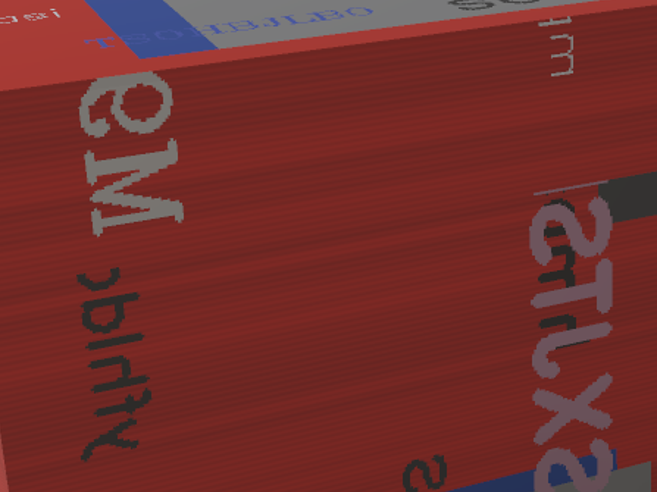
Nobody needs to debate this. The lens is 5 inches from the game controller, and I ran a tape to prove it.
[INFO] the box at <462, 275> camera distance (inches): 7
